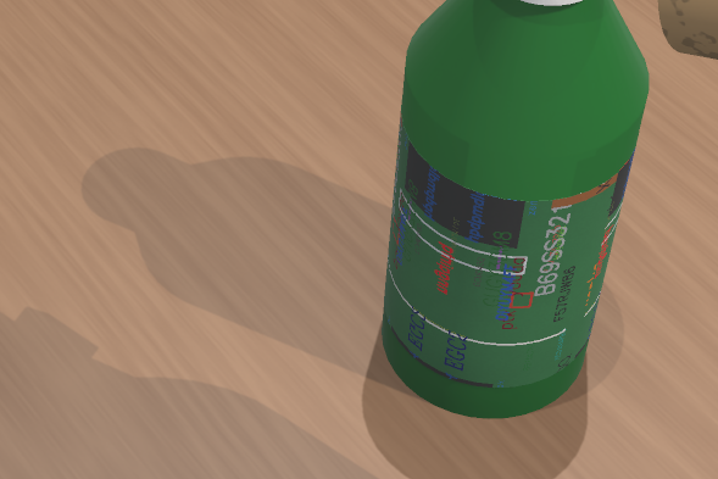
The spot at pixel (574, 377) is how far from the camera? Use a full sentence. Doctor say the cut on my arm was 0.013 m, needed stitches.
The camera sees the spot at pixel (574, 377) at a depth of 0.49 m.
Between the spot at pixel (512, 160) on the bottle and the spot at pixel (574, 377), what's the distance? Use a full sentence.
Measured point to point, the spot at pixel (512, 160) on the bottle and the spot at pixel (574, 377) are 0.108 m apart.
